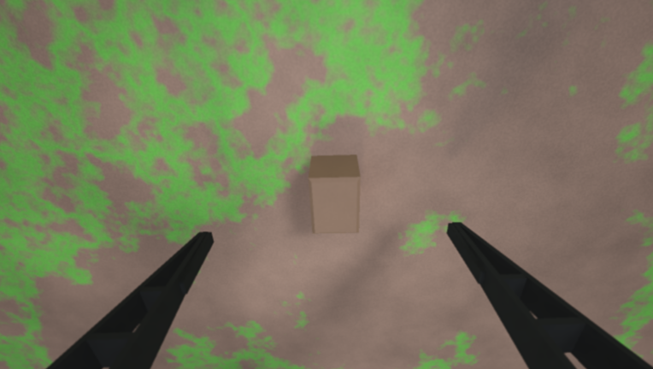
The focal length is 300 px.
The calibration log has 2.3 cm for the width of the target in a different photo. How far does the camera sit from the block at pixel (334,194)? About 11.1 cm.
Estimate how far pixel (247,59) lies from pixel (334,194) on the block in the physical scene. About 5.7 cm.
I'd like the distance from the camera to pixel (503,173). About 12.9 cm.
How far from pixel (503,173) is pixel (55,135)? About 18.8 cm.
